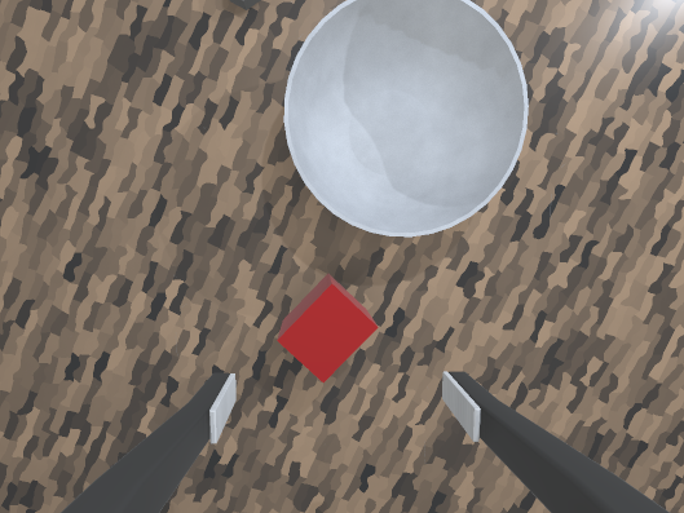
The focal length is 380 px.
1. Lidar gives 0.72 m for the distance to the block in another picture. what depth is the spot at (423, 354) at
0.35 m
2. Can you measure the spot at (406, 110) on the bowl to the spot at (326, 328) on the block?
0.194 m
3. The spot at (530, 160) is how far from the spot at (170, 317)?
0.345 m
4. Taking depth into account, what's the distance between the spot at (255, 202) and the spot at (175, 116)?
0.097 m
